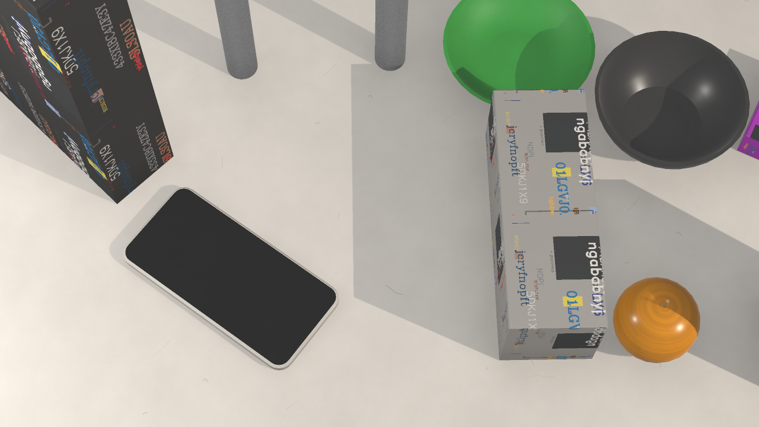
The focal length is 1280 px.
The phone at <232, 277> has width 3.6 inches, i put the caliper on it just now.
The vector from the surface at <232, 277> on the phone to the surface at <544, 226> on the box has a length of 11.2 inches.
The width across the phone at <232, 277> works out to 3.6 inches.
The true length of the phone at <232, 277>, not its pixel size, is 7.5 inches.
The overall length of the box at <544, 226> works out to 9.4 inches.
